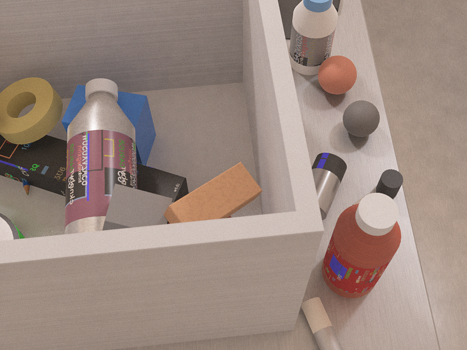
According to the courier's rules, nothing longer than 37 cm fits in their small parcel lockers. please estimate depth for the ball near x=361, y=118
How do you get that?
Actual size ≈ 3.8 cm
Edge pixels: (343, 112), (378, 124)
Size in pixels = √((378 - 343)² + (124 - 112)²) = 37 px
Focal length ≈ 560 px
Depth = focal length · actual size / size in pixels = 560 · 3.8 / 37 = 57.5 cm
